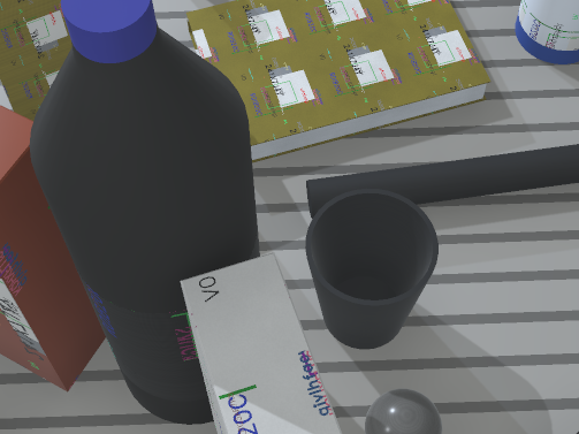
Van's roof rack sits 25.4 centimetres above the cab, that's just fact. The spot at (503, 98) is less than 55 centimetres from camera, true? no
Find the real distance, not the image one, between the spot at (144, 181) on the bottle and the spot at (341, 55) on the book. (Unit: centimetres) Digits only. 34.5
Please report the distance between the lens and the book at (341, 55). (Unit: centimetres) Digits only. 68.9
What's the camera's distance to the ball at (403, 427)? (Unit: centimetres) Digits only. 53.7
